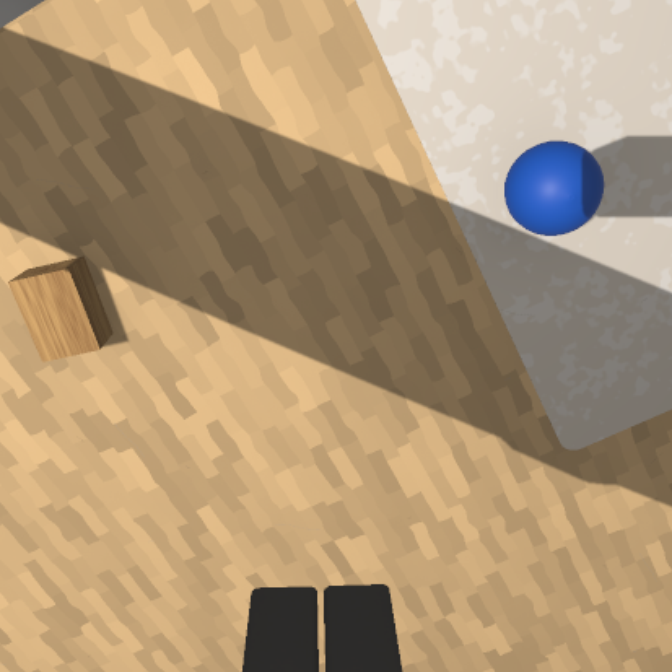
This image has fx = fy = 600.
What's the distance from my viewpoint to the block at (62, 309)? 27cm
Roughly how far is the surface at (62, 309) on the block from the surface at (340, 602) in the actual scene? 21.8cm
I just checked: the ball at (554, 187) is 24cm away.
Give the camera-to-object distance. 24cm
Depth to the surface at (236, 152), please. 26.7cm
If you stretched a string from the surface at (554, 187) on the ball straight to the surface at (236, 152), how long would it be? 13.7cm
